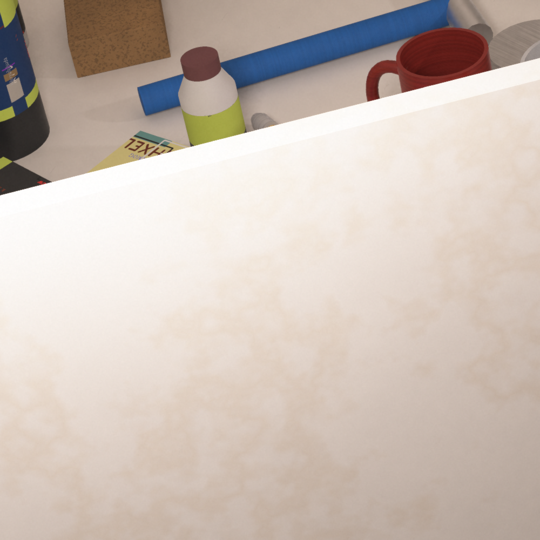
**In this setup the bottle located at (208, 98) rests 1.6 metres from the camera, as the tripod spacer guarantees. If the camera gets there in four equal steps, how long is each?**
0.4 metres

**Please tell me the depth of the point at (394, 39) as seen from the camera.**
1.72 metres

